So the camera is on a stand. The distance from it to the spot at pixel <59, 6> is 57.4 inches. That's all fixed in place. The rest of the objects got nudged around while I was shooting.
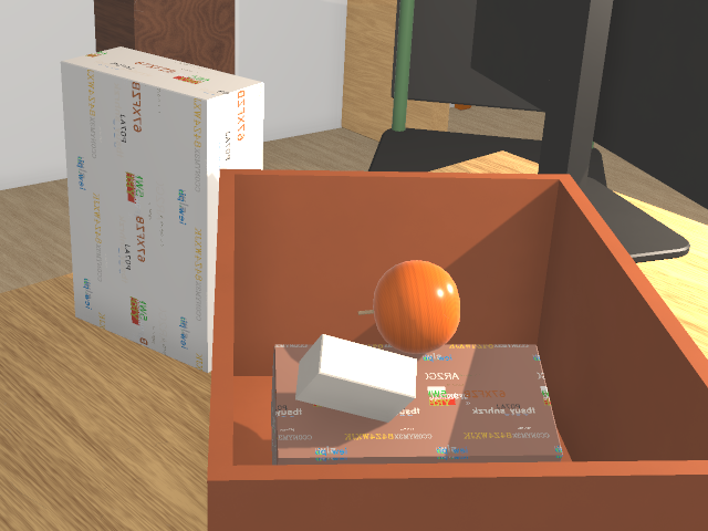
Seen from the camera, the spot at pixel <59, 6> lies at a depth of 57.4 inches.
